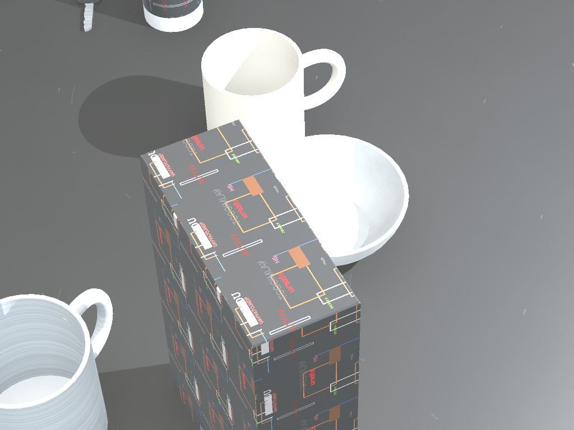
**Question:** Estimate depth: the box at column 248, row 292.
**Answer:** 28.5 in.

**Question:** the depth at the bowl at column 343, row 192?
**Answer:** 41.6 in.

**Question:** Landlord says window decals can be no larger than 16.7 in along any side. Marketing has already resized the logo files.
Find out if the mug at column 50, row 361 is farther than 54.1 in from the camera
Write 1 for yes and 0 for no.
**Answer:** 0

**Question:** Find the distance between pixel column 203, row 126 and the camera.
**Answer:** 43.8 in.

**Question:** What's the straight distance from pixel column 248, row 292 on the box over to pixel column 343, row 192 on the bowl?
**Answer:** 13.4 in.

